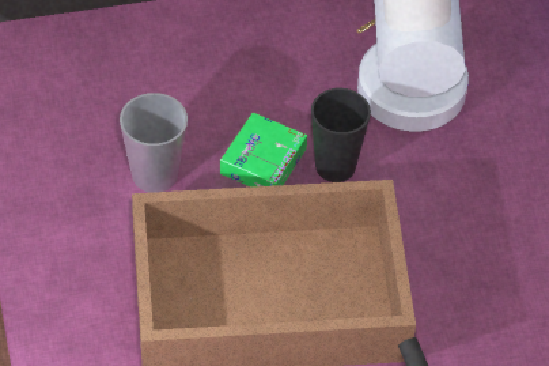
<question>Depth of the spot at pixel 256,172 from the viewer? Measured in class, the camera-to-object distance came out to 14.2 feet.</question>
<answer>14.2 feet.</answer>
